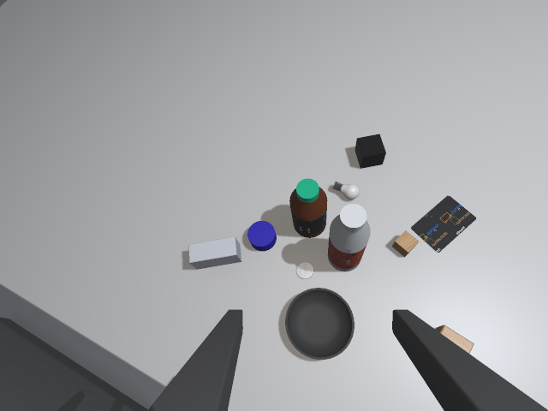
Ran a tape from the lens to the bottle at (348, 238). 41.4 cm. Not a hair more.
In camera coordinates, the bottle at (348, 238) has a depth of 41.4 cm.
